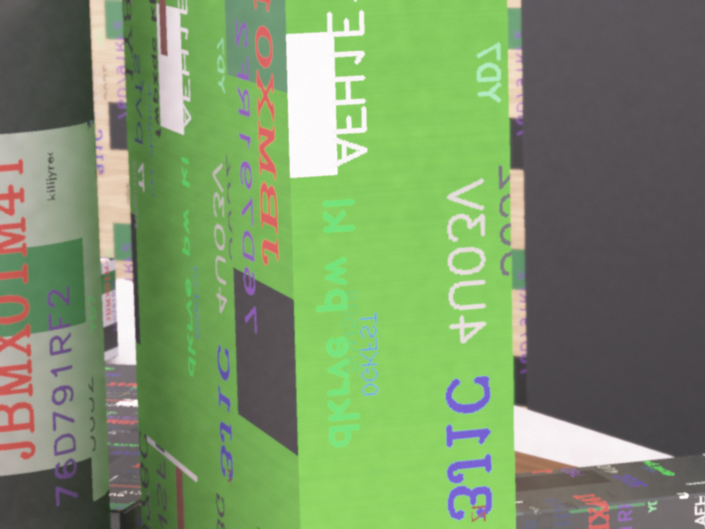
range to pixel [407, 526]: 72 cm
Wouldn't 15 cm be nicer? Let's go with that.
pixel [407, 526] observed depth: 72 cm
